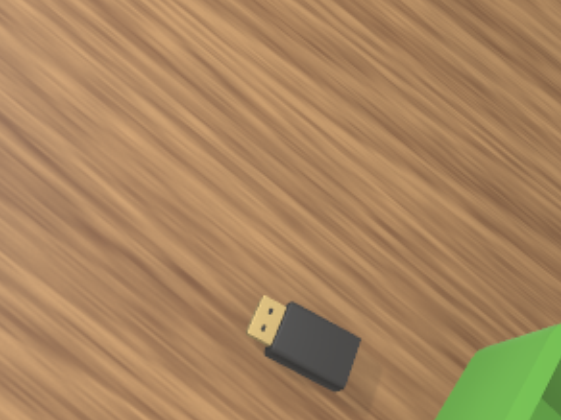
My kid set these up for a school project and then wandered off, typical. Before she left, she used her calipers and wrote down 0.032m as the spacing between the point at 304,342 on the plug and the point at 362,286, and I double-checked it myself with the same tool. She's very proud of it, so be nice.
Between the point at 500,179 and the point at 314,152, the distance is 0.076m.
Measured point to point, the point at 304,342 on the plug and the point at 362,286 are 0.032m apart.
